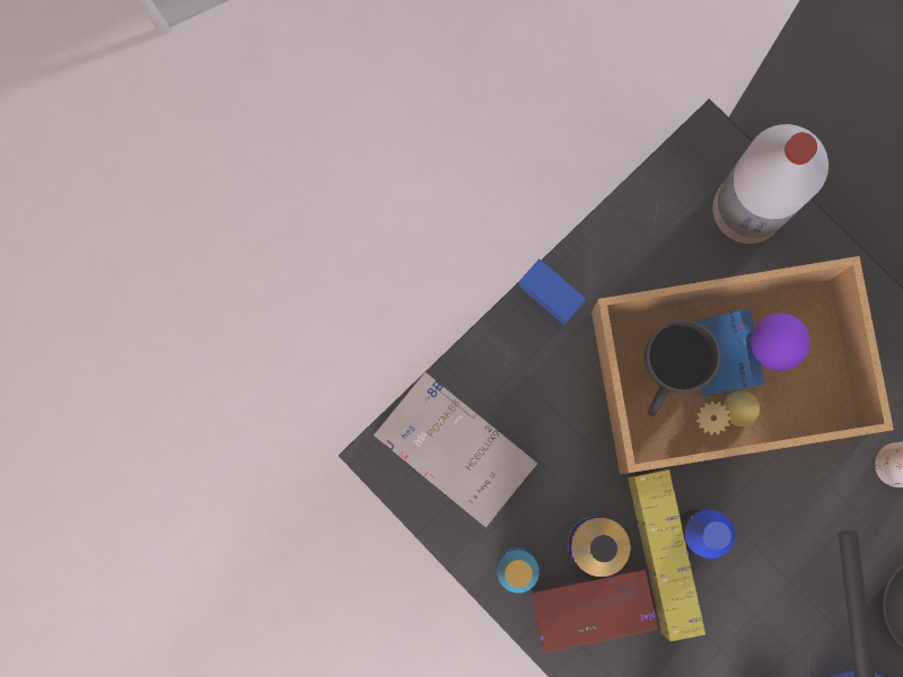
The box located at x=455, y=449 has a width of 0.1 meters.
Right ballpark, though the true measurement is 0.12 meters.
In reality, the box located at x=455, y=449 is 0.12 meters wide.
